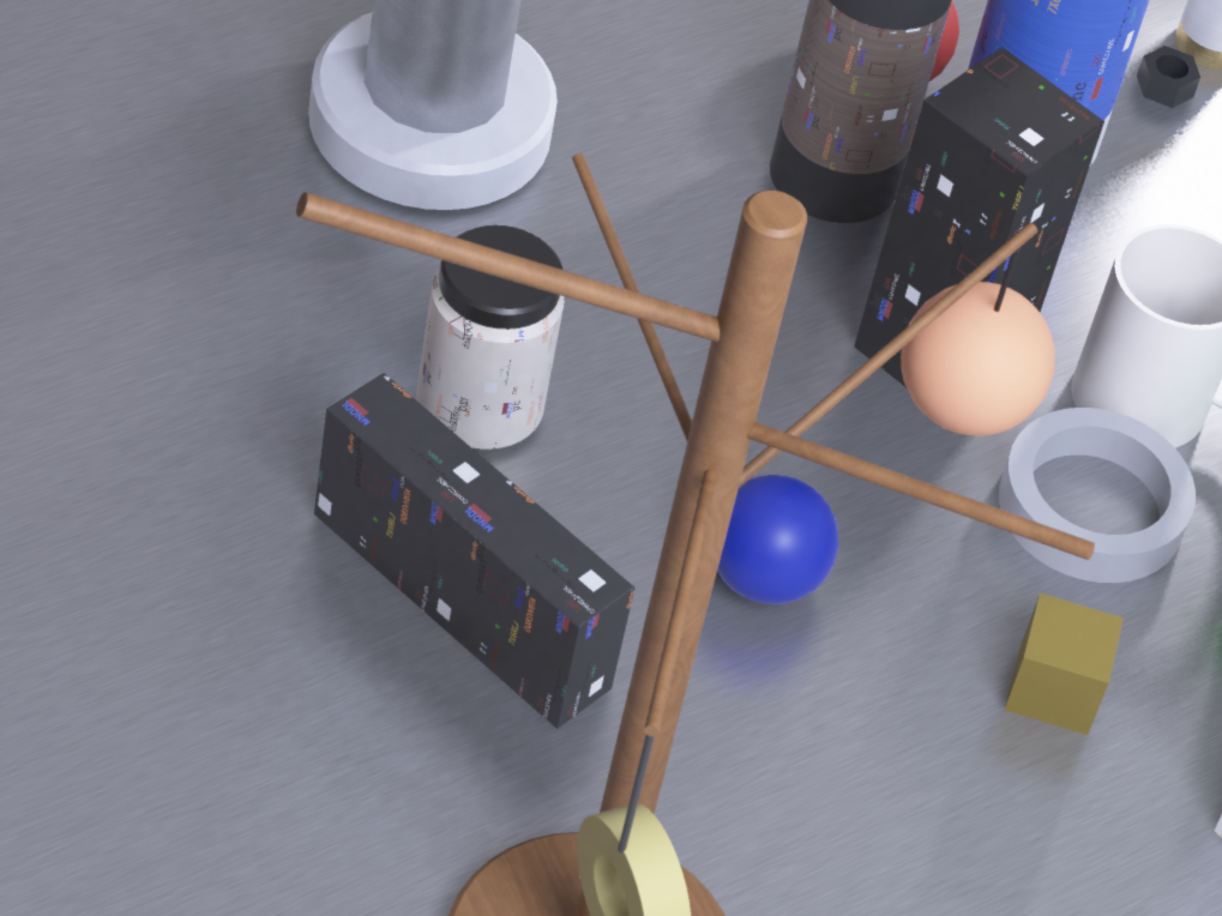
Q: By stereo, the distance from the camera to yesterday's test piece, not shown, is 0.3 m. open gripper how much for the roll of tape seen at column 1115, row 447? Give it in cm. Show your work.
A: Depth ≈ 189.9 cm
Opposite edges: (1006, 465), (1187, 525)
Size in the image = √((1187 - 1006)² + (525 - 465)²) = 191 px
Focal length ≈ 3560 px
Physical size = depth × size in the image / focal length = 189.9 × 191 / 3560 = 10.2 cm
